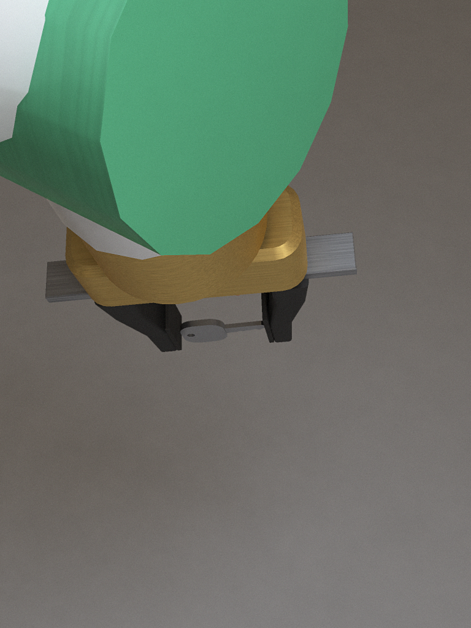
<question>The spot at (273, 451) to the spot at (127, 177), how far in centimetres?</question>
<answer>Approximately 71.3 cm.</answer>
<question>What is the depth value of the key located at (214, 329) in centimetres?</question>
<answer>Roughly 44.2 cm from the viewpoint.</answer>
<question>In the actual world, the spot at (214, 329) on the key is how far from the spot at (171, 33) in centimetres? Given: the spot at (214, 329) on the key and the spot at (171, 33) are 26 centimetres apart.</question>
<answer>The stated value is 26 cm.</answer>
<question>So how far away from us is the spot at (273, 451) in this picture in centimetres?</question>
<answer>It's 88 cm away.</answer>
